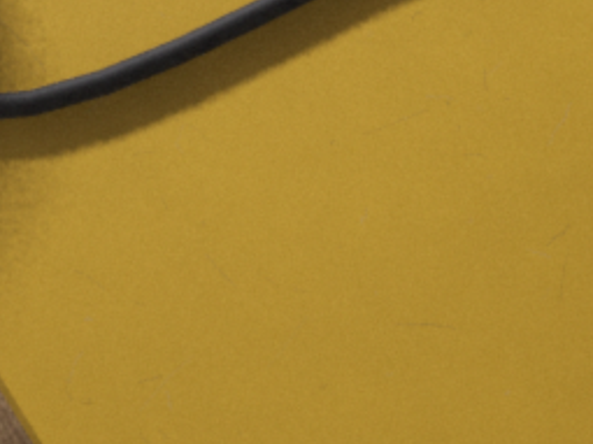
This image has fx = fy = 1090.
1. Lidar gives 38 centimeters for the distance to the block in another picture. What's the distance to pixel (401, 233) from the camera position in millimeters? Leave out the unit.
253
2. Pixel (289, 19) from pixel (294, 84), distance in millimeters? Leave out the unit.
16
